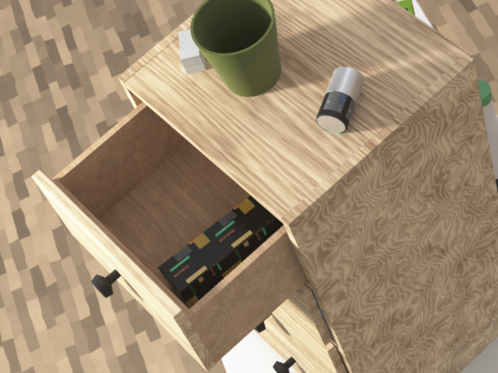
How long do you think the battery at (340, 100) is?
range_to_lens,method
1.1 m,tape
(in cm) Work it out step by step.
Distance = 110.0 cm (from the question)
Endpoints: (328, 131), (352, 68)
Apparent size = √((352 − 328)² + (131 − 68)²) = 67 px
Focal length ≈ 1340 px
Physical size = distance × apparent size / focal length = 110.0 × 67 / 1340 = 5.5 cm
